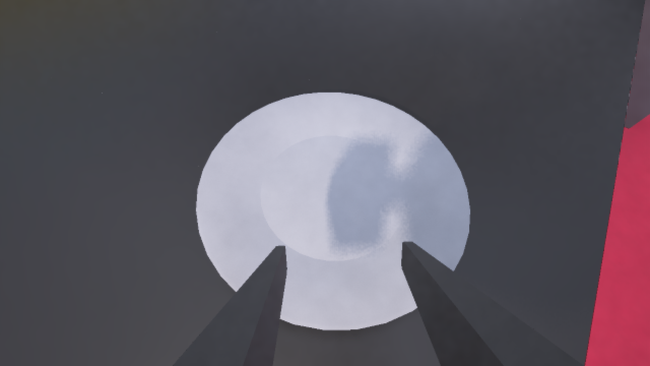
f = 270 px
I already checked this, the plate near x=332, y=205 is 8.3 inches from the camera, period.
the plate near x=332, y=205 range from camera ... 8.3 inches
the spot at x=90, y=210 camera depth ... 8.1 inches
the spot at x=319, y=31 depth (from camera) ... 14 inches
